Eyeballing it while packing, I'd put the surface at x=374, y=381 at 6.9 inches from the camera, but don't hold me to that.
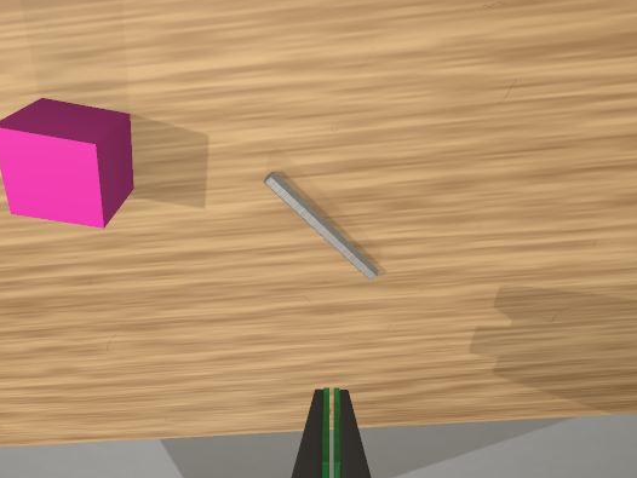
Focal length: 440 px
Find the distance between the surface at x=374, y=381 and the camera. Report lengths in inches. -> 8.7 inches
